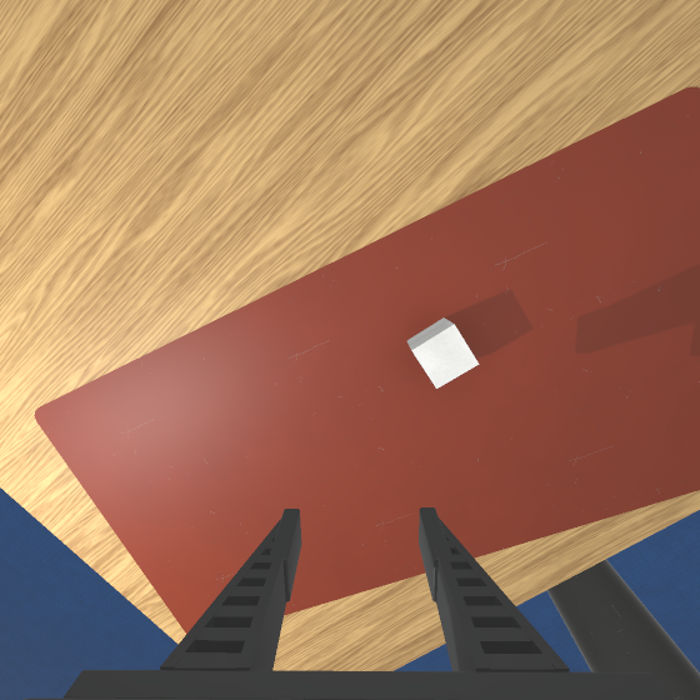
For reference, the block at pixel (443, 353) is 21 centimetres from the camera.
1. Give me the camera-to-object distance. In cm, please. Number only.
21
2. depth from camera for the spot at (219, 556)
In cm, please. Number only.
30.3
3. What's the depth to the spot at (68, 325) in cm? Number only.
26
